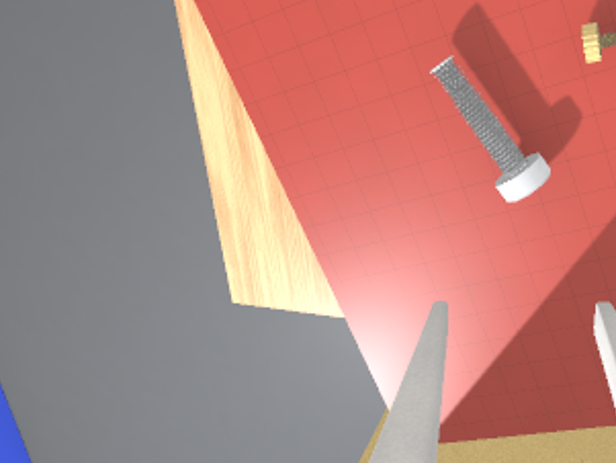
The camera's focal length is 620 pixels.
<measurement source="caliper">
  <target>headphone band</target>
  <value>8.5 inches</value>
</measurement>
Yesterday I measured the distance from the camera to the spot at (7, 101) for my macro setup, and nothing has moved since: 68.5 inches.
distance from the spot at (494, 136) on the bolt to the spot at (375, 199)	3.9 inches
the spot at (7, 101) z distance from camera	68.5 inches
